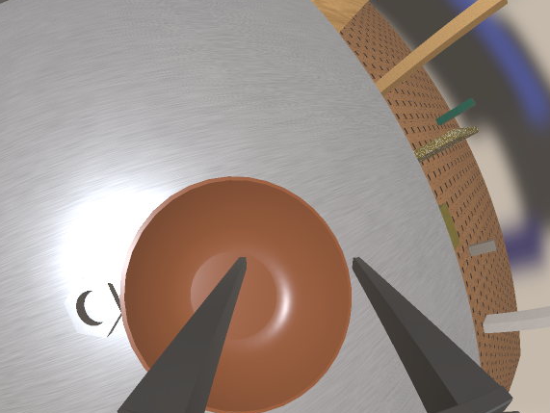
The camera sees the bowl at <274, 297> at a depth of 0.205 m.
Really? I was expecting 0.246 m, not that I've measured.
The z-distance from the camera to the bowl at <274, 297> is 0.205 m.
